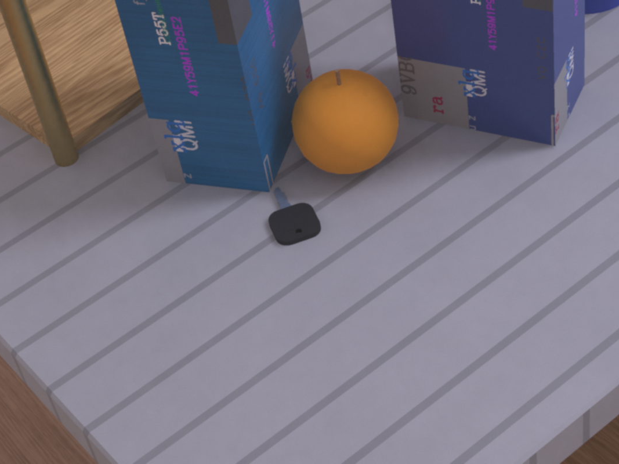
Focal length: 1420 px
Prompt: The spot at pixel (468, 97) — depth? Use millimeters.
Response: 845

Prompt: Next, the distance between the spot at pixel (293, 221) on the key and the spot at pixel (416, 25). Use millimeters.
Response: 134

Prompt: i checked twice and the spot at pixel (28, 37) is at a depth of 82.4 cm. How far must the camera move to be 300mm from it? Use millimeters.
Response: 524

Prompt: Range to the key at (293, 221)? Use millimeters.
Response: 830

